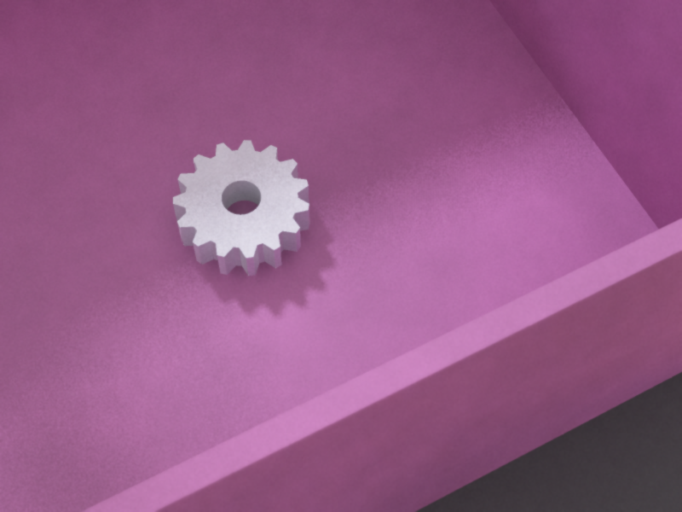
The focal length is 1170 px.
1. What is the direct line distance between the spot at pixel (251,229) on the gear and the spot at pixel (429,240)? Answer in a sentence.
I'd say 6.3 centimeters.
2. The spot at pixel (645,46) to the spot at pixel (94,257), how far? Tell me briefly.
~19.7 centimeters
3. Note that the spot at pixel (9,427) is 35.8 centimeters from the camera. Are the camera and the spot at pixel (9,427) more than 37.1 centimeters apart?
no
